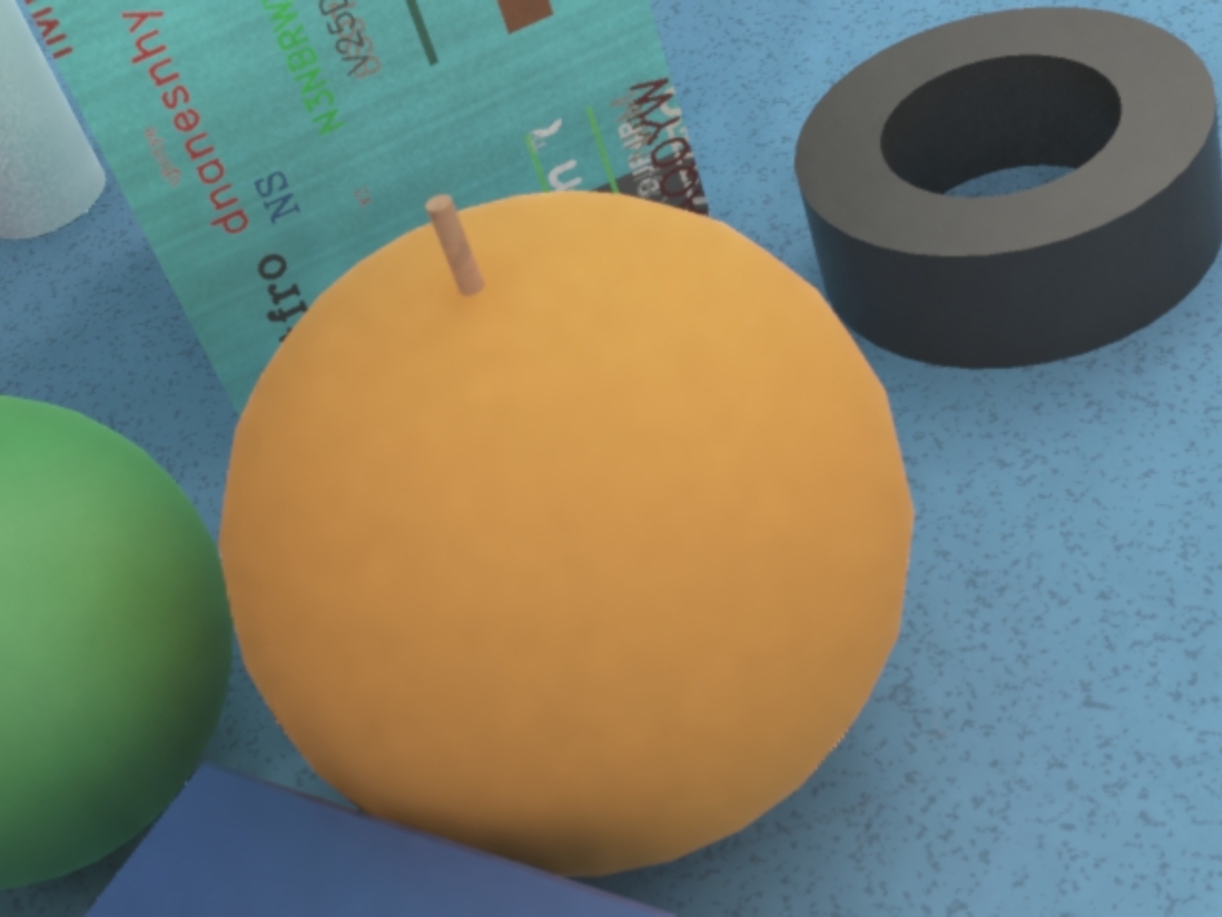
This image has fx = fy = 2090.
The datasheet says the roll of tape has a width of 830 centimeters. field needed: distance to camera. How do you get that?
830 centimeters can't be right, so I'll go by the picture.
Actual size ~ 5.3 cm
Opposite edges: (812, 236), (1219, 140)
Apparent size = sqrt((1219 - 812)**2 + (236 - 140)**2) = 418 px
Depth = focal length * actual size / apparent size = 2090 * 5.3 / 418 = 26.5 cm
